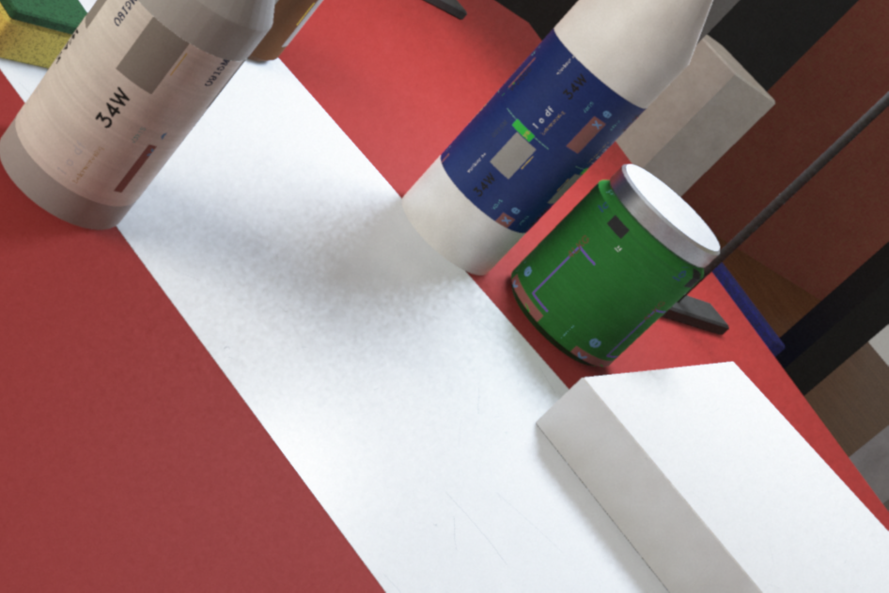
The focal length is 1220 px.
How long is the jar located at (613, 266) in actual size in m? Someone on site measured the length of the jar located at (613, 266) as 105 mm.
0.105 m.
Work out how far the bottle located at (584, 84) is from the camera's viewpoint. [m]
Around 0.605 m.
